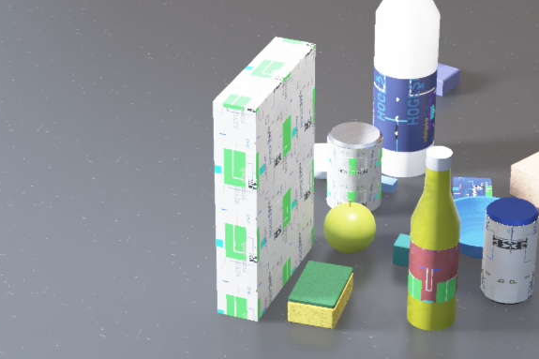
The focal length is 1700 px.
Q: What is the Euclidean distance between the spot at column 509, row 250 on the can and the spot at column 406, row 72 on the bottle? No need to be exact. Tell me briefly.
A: Looks like 36 cm.
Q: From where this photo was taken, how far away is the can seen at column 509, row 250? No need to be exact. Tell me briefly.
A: I'd estimate 208 cm.
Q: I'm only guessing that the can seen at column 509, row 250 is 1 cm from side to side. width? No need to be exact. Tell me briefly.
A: Something like 7 cm.
